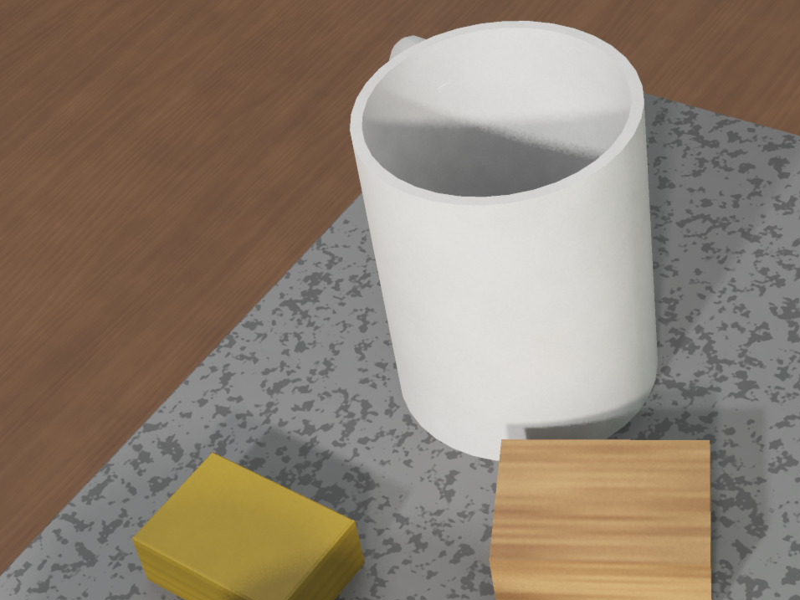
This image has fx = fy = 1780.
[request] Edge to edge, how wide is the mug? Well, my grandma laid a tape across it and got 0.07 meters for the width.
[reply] 0.07 meters
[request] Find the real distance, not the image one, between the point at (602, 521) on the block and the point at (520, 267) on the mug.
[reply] approx. 0.065 meters
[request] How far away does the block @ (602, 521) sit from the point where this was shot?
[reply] approx. 0.433 meters
